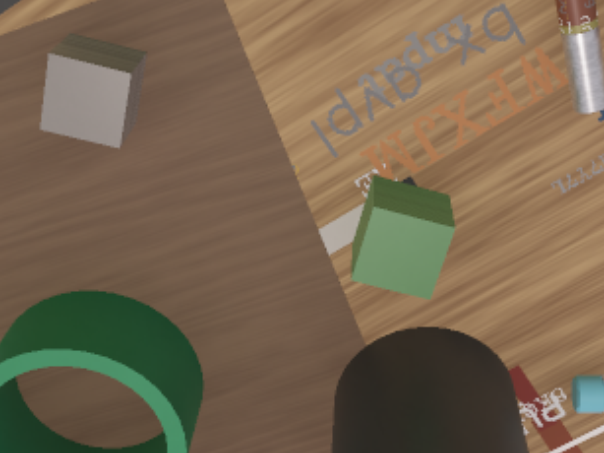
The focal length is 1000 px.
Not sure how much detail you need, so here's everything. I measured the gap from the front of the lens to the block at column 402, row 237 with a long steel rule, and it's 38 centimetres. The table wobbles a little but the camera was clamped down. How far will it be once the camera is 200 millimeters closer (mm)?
180 millimeters
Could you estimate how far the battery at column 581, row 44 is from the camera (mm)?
Approx. 363 millimeters
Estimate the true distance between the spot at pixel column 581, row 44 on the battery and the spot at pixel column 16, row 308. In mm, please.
Approx. 257 millimeters
